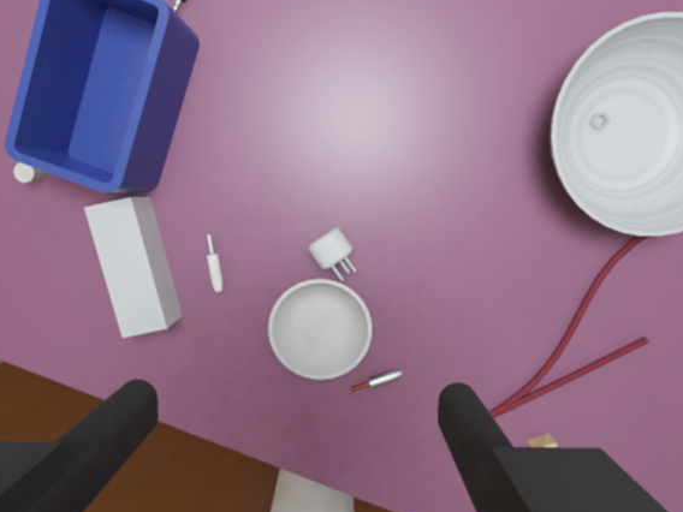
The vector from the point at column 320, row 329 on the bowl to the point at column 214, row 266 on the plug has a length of 11 centimeters.
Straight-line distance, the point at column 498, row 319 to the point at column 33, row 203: 41 centimeters.
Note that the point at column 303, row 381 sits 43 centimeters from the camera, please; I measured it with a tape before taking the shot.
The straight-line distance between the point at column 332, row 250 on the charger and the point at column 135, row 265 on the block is 16 centimeters.
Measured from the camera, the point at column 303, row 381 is 43 centimeters away.
